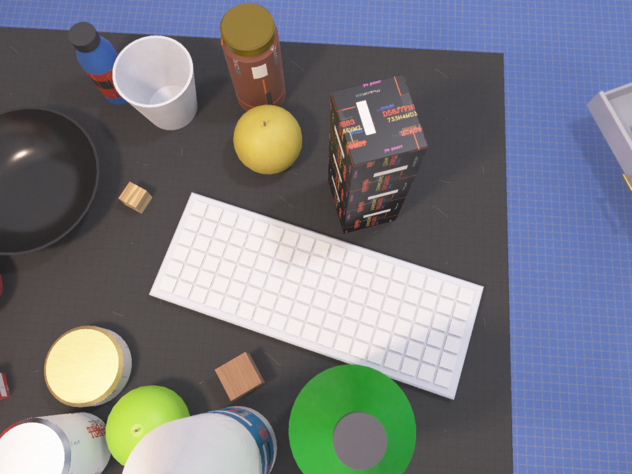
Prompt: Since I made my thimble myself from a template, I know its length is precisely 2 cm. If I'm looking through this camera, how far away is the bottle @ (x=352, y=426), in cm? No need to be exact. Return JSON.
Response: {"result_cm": 31}

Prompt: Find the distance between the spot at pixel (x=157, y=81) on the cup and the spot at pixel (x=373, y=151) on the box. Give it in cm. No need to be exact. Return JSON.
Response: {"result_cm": 36}

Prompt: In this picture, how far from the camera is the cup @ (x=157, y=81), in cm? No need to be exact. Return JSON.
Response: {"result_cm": 69}

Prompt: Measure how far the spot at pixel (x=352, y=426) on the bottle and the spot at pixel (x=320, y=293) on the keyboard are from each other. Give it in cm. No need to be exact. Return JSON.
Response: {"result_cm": 32}

